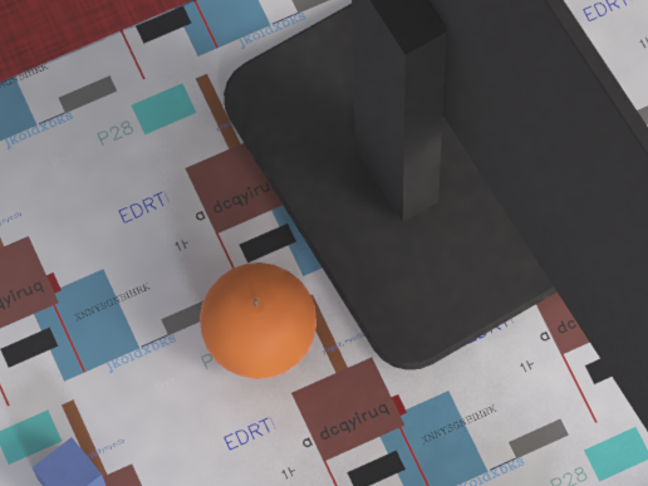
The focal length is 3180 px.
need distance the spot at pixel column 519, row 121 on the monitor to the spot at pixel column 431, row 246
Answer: 0.29 meters
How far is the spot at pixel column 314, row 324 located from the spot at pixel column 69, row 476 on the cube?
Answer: 0.17 meters
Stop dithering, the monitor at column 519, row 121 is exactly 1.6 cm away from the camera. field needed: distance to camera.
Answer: 1.6 cm can't be right. It looks like about 1.61 meters.
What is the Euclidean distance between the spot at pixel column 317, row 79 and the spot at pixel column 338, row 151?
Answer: 0.05 meters
